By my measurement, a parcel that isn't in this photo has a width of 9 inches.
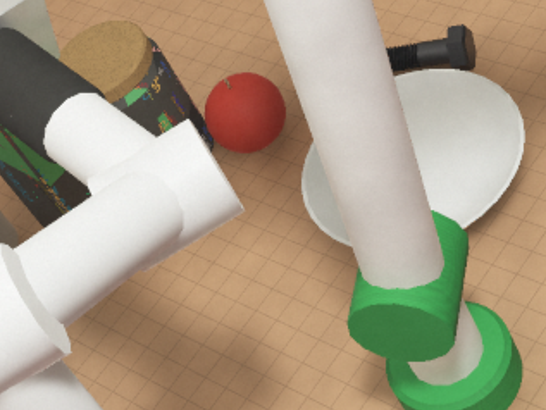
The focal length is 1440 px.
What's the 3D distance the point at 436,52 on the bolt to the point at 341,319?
Roughly 9 inches
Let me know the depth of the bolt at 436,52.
Roughly 42 inches
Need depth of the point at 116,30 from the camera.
Roughly 42 inches
